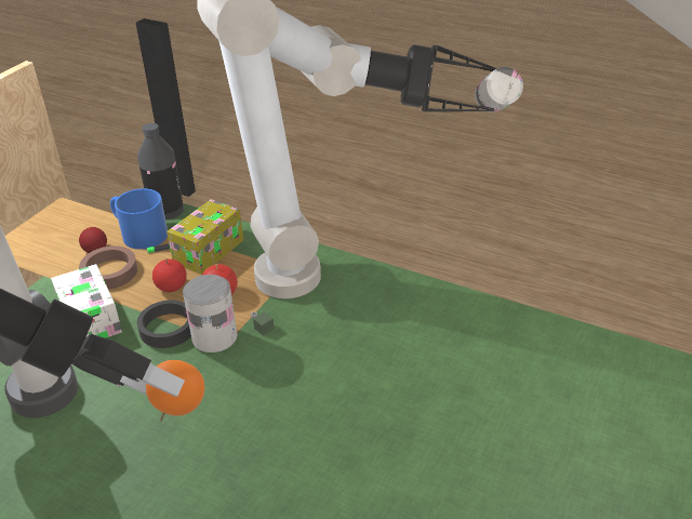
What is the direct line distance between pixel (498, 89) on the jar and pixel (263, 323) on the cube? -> Approximately 56 centimeters.
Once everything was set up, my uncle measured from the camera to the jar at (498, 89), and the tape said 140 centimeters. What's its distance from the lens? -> 140 centimeters.
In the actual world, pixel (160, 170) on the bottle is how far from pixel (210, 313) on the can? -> Approximately 43 centimeters.
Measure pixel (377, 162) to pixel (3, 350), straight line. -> Approximately 250.5 centimeters.
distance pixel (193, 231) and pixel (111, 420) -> Approximately 40.4 centimeters.
